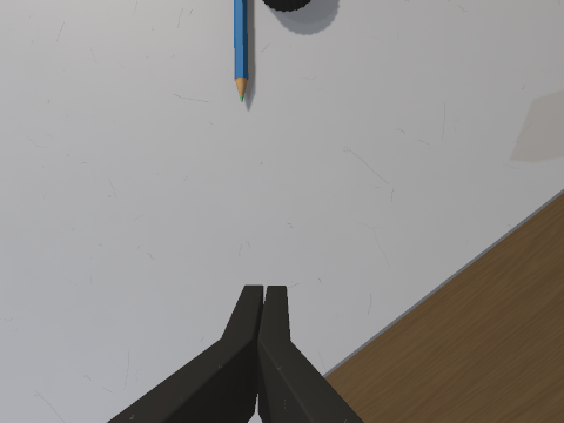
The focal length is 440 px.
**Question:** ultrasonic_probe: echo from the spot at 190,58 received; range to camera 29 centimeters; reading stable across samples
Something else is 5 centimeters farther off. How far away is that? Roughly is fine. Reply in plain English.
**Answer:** Going by the figure you gave, it's 34 centimeters.

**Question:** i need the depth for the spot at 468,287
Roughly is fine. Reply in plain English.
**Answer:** The range from the camera to the spot at 468,287 is 113 centimeters.

